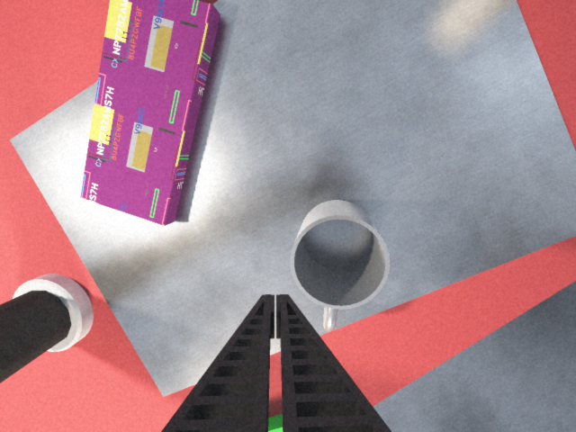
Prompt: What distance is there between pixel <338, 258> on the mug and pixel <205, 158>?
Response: About 17cm.

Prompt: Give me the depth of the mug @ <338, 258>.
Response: Its depth is about 31.8cm.

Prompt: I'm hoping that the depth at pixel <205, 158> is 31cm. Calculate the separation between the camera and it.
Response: That's 32.1cm.

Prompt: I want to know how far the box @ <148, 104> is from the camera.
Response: Maybe 29.6cm.

